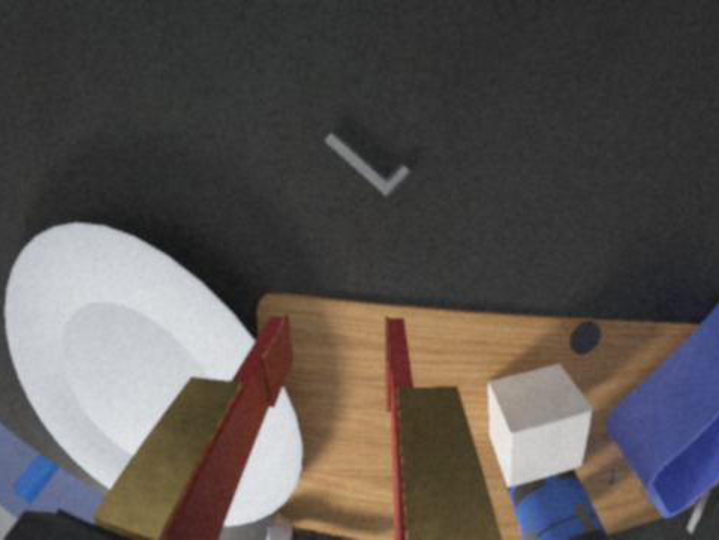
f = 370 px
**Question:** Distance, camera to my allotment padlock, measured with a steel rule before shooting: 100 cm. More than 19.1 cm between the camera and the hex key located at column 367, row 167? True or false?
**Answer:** false

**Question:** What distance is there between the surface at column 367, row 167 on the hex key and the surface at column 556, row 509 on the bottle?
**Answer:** roughly 22.2 cm

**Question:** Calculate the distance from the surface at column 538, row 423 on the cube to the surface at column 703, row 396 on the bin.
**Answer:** roughly 12.7 cm

